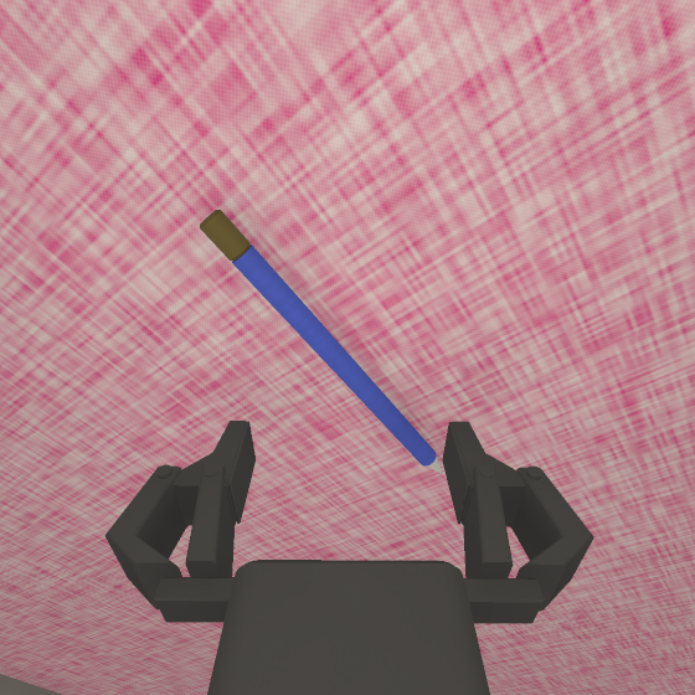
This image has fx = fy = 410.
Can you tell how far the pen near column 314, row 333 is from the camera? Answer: 0.148 m
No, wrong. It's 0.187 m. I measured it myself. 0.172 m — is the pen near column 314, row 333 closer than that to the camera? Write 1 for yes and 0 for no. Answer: 0
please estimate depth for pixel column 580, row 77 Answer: 0.137 m
